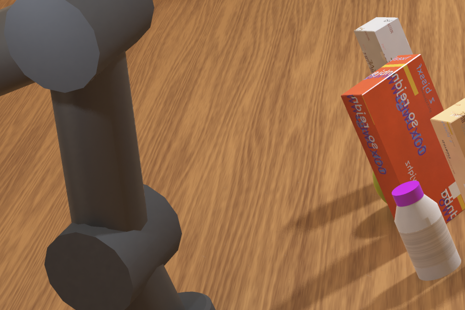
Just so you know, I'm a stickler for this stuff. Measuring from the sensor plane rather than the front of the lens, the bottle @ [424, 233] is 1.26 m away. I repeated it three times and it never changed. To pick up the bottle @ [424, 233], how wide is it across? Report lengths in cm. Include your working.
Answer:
Depth ~ 126.0 cm (your figure)
Edge pixels: (401, 239), (444, 221)
Size in pixels = sqrt((444 - 401)**2 + (239 - 221)**2) = 47 px
Focal length ~ 1560 px
Physical size = depth * size in pixels / focal length = 126.0 * 47 / 1560 = 3.8 cm
